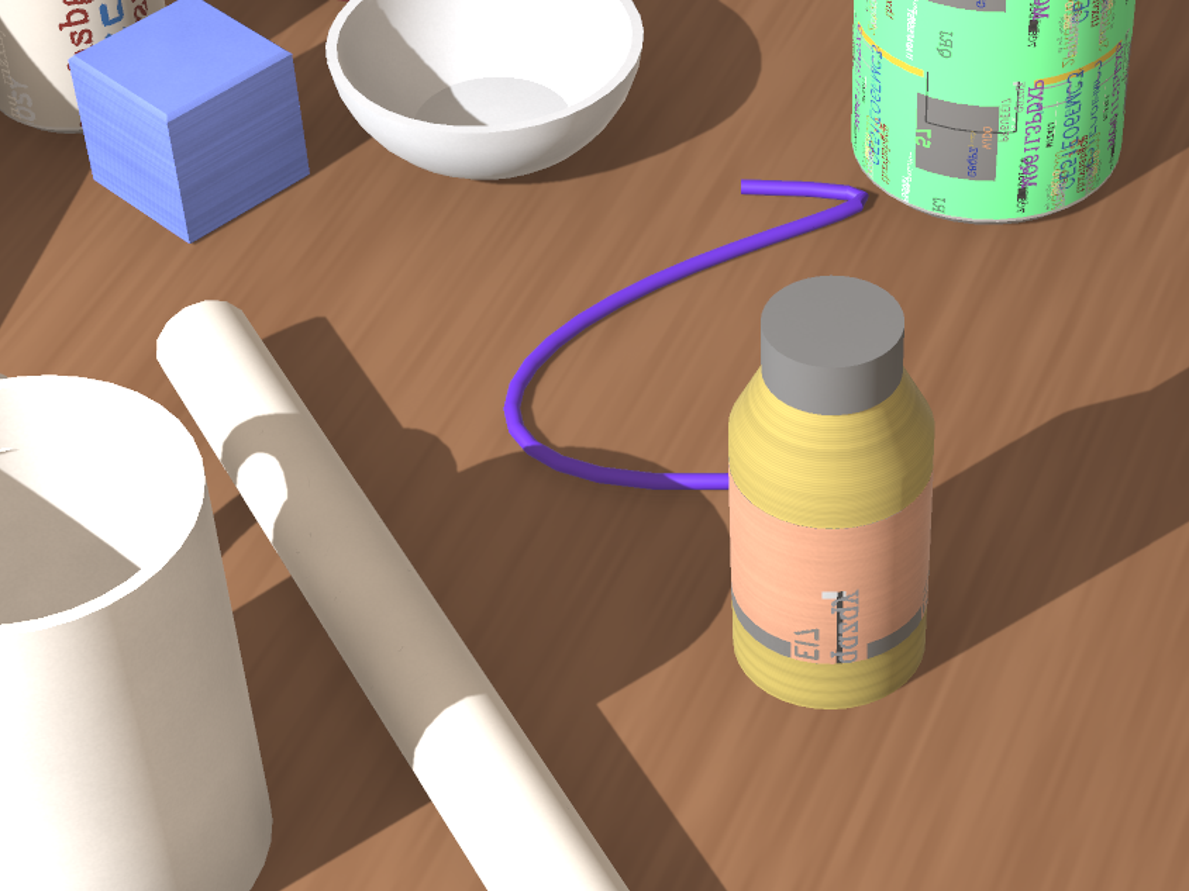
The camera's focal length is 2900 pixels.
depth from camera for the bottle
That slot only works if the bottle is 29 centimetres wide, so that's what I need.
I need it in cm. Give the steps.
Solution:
Actual size ≈ 4.3 cm
Edge pixels: (730, 492), (931, 492)
Size in pixels = 931 - 730 = 201 px
Distance from the camera = focal length * actual size / size in pixels = 2900 * 4.3 / 201 = 62.0 cm
